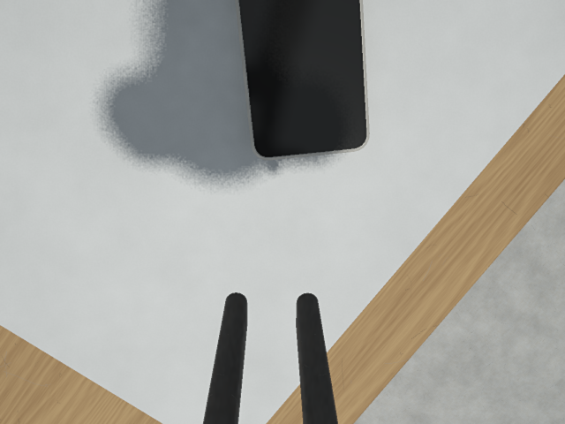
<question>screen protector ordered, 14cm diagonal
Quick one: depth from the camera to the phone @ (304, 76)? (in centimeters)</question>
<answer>28.3</answer>
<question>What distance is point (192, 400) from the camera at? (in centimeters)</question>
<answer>33.7</answer>
